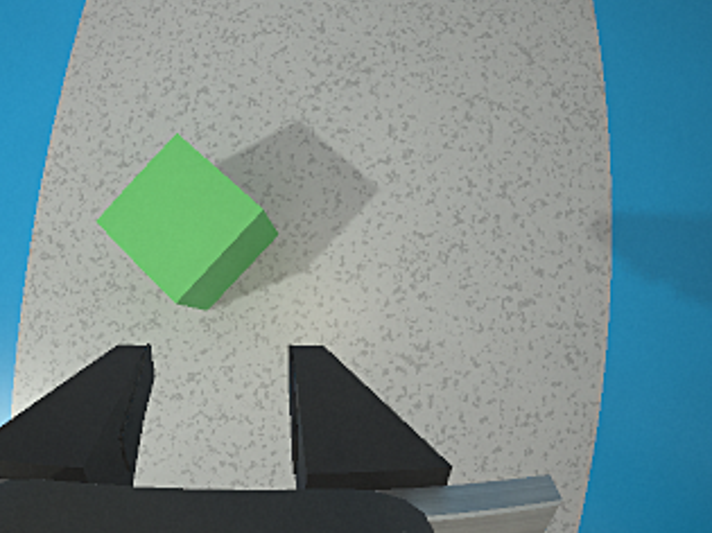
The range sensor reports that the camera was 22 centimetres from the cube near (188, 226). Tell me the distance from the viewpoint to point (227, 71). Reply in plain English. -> Depth: 28.7 centimetres.
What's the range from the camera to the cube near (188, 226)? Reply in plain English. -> The camera is 22 centimetres from the cube near (188, 226).
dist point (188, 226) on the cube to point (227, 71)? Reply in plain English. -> It comes to 11.6 centimetres.
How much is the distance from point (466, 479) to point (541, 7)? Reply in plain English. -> I get 27.3 centimetres.
